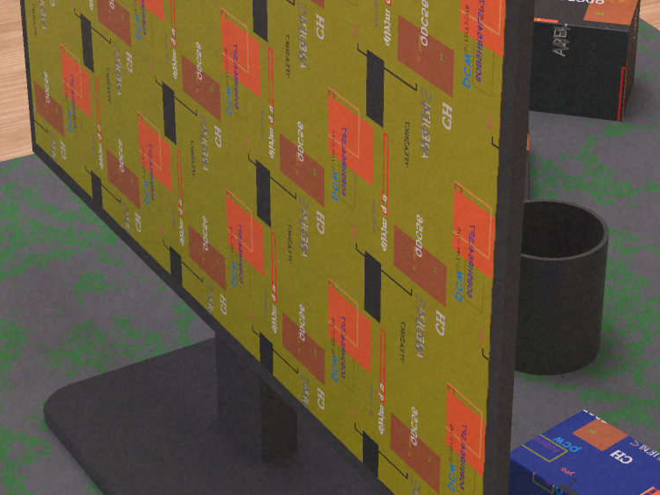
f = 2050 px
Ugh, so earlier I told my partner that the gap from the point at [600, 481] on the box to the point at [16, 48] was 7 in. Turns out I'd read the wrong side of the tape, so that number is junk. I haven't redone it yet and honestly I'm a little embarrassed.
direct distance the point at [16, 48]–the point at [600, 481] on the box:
86 in
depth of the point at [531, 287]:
51 in
